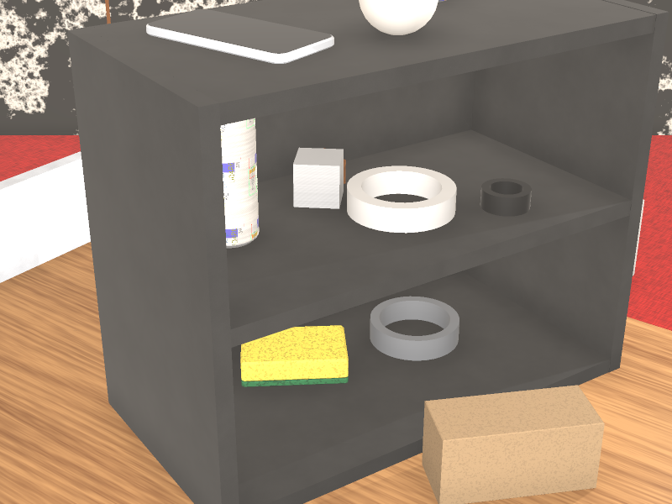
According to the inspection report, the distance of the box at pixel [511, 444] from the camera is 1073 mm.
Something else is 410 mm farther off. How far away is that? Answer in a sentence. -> That would be 1483 mm.
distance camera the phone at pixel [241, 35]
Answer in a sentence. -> The camera sees the phone at pixel [241, 35] at a depth of 1012 mm.
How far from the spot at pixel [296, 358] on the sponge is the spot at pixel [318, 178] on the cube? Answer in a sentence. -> A straight line from the spot at pixel [318, 178] on the cube to the spot at pixel [296, 358] on the sponge would be 215 mm long.
